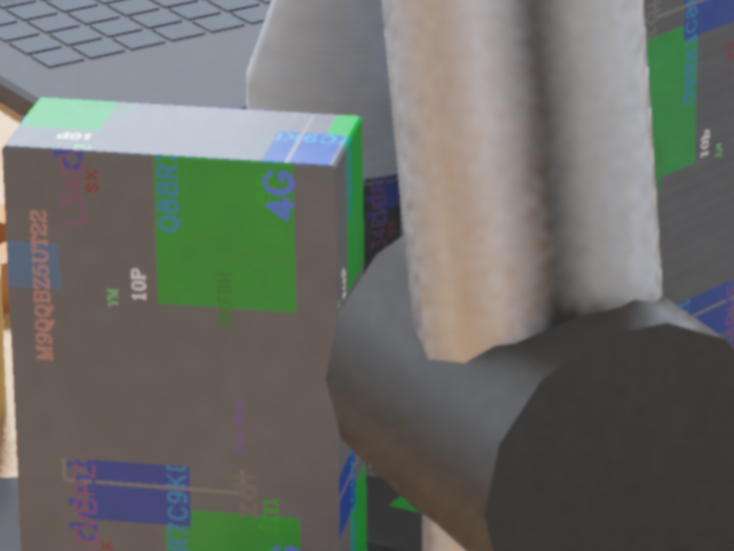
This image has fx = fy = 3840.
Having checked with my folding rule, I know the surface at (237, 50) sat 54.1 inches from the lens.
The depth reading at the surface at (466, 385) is 28 inches.
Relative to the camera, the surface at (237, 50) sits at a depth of 54.1 inches.
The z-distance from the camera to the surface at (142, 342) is 35.5 inches.
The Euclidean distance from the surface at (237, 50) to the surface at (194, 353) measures 19 inches.
